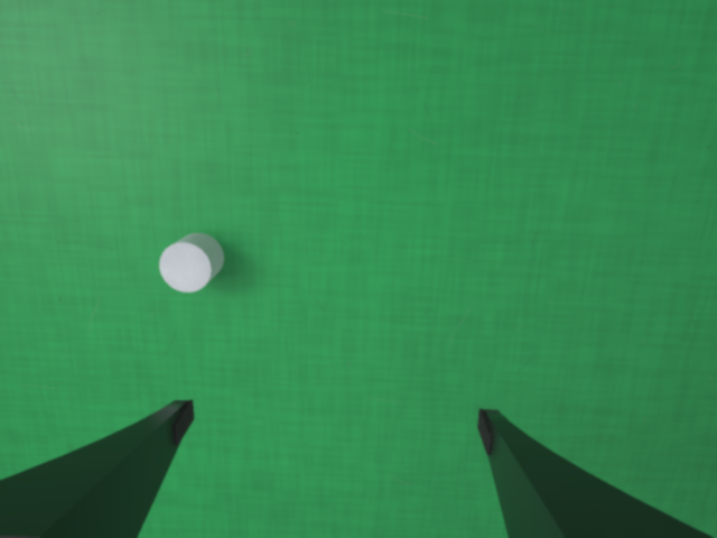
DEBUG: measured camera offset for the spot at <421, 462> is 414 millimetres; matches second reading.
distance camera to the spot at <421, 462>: 414 millimetres
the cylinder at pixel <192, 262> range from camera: 338 millimetres
